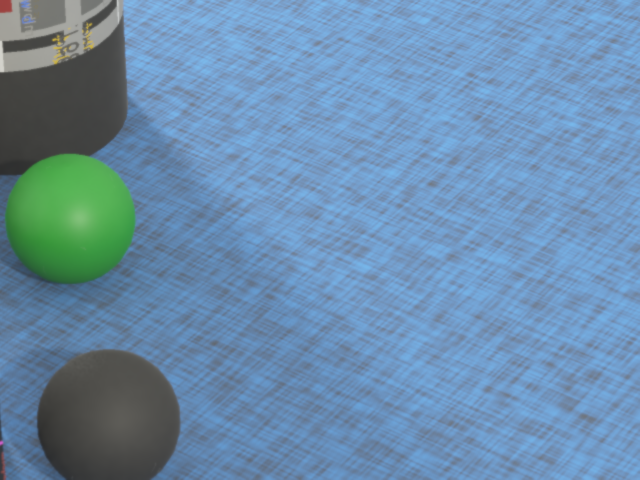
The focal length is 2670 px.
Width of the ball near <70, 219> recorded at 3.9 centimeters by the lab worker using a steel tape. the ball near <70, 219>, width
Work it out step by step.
Actual size = 3.9 cm, as given
There's nothing to calculate: the width is 3.9 cm.
